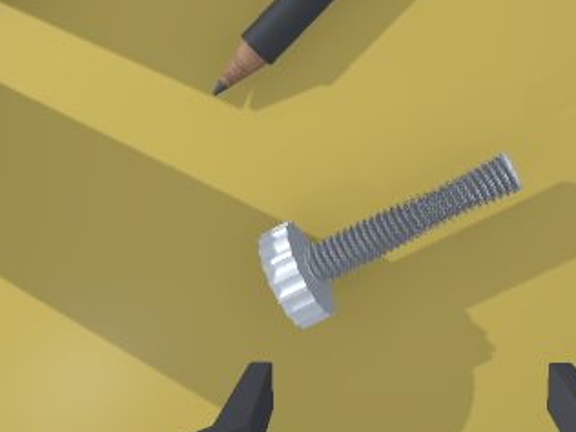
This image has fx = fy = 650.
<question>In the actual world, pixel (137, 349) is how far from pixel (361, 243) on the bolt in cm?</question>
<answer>11 cm.</answer>
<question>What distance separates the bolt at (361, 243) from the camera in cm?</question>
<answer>22.9 cm.</answer>
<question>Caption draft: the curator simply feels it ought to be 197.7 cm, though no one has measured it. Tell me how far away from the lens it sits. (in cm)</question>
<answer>22.9 cm.</answer>
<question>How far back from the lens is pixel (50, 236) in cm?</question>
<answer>27.6 cm.</answer>
